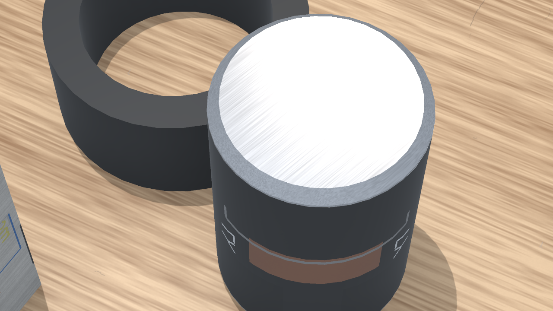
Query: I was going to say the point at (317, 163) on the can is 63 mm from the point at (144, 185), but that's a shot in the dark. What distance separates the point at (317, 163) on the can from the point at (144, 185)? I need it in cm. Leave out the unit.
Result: 13.8
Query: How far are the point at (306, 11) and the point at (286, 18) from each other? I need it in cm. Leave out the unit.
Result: 7.6
